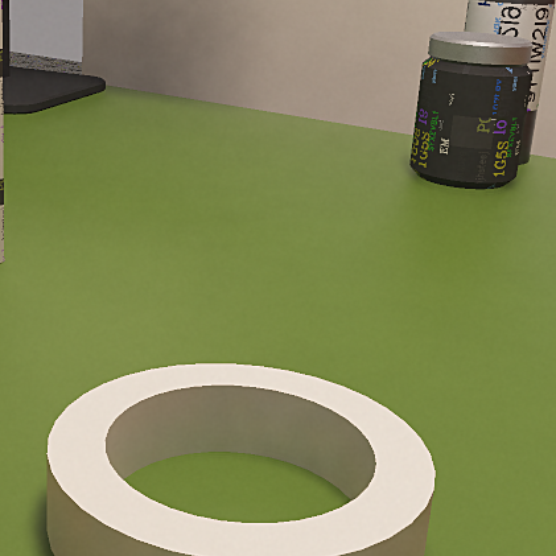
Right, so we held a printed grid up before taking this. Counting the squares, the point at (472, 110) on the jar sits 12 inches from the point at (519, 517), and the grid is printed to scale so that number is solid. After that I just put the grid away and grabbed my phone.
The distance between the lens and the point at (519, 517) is 9.4 inches.
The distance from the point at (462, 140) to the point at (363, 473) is 12.3 inches.
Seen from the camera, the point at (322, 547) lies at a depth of 7.4 inches.
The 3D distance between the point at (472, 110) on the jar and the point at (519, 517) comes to 12 inches.
